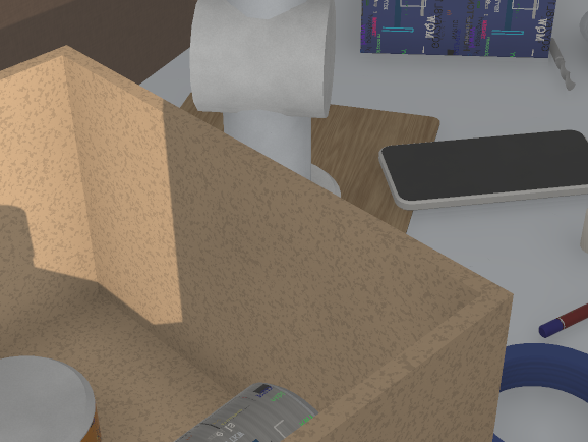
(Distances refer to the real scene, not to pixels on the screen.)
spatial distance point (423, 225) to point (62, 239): 25 centimeters
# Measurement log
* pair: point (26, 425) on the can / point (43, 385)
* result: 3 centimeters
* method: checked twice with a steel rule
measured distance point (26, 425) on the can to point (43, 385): 3 centimeters
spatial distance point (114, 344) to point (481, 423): 29 centimeters
